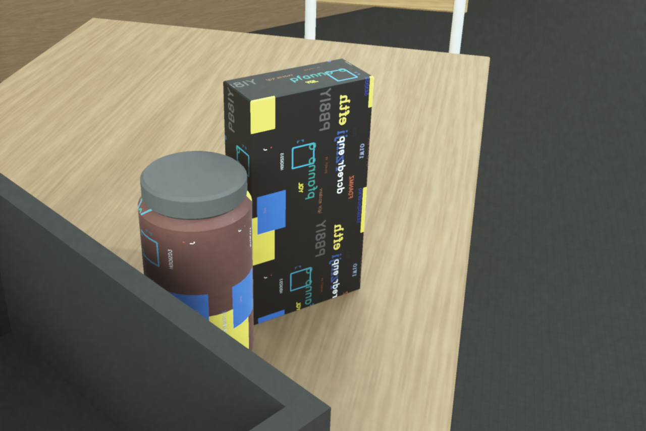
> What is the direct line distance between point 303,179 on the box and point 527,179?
90.9 in
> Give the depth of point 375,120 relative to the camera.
36.1 in
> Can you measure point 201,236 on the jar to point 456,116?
19.6 in
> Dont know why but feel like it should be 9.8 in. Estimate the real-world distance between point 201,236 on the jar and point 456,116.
19.6 in
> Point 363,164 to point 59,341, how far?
9.1 in
